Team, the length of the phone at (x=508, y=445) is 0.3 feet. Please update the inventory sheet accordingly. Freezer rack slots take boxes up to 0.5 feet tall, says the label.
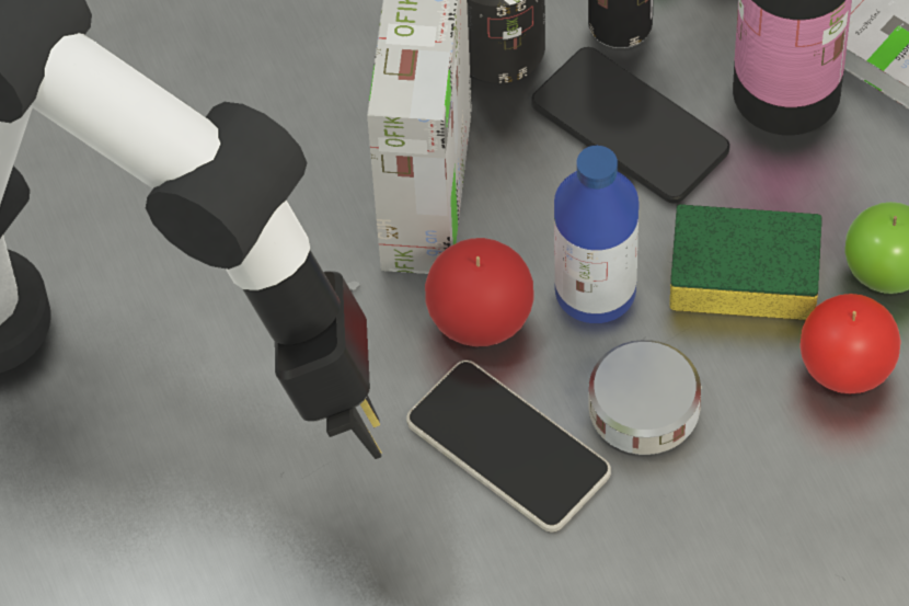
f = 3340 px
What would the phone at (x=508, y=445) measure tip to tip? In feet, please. 0.3 feet
